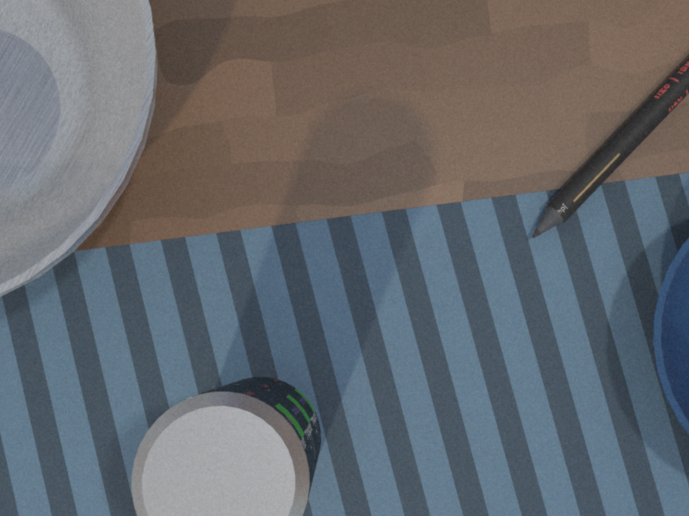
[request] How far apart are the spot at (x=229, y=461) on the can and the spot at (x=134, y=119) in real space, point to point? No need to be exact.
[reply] The vector from the spot at (x=229, y=461) on the can to the spot at (x=134, y=119) has a length of 17cm.
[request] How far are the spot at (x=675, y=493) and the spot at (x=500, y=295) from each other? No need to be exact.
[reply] The distance from the spot at (x=675, y=493) to the spot at (x=500, y=295) is 12cm.
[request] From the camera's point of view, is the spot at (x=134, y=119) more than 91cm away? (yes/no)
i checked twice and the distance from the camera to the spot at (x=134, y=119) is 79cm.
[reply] No
